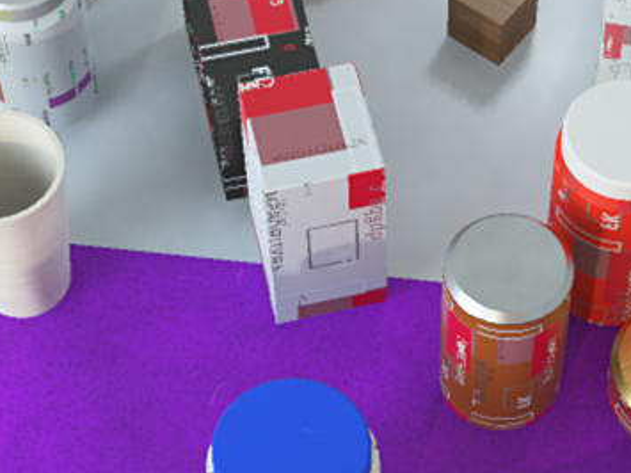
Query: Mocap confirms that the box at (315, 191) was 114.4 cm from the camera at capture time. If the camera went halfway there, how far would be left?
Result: 57.2 cm
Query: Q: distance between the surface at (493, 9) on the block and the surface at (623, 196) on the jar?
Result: 22.2 cm
